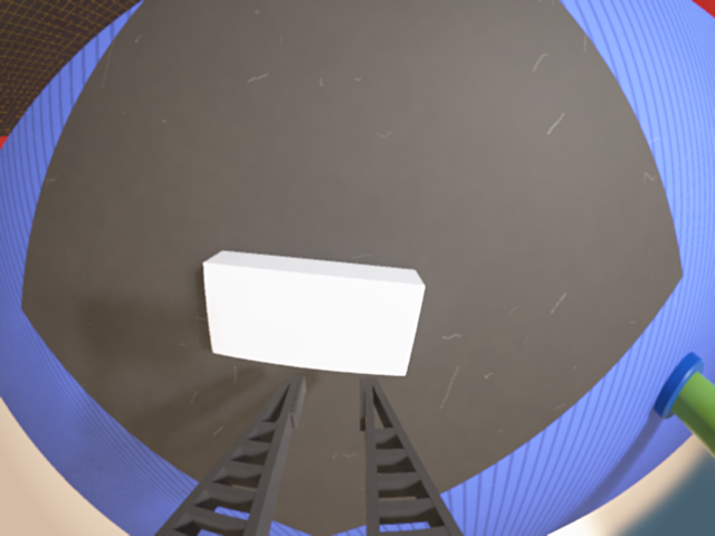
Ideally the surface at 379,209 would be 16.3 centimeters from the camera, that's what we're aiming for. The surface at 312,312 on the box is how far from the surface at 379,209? 5.3 centimeters.
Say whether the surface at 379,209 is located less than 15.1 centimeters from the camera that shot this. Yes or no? Yes.
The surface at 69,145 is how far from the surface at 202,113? 11.1 centimeters.
